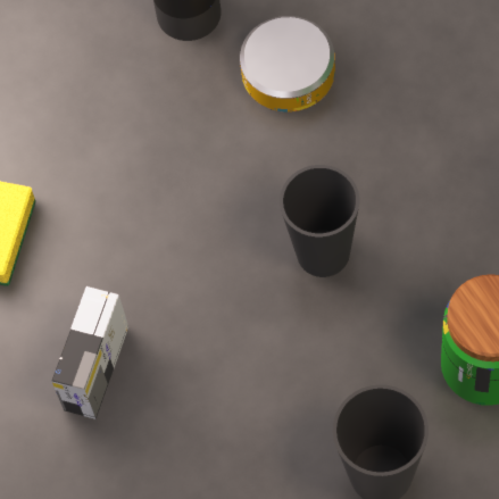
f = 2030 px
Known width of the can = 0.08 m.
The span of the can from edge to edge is 0.08 m.
